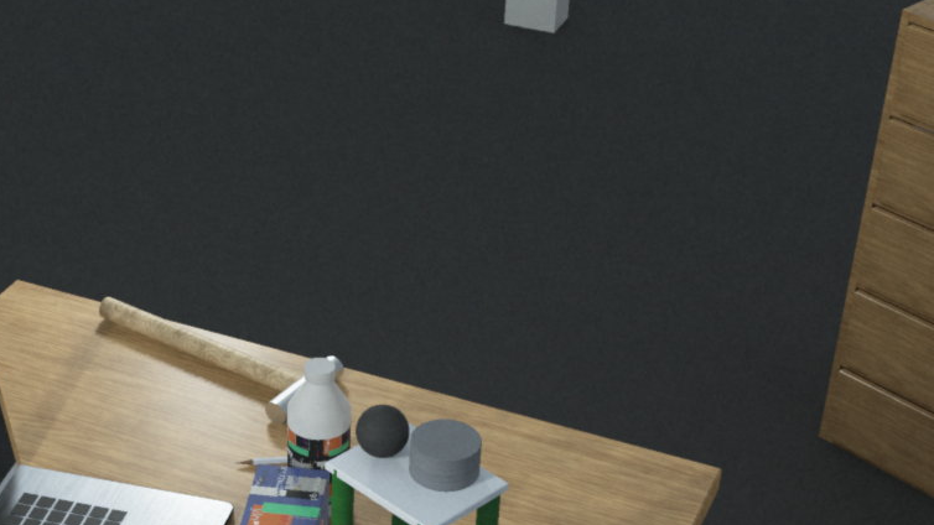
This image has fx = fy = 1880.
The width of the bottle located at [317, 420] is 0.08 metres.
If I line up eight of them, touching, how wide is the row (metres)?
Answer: It works out to 0.64 metres.
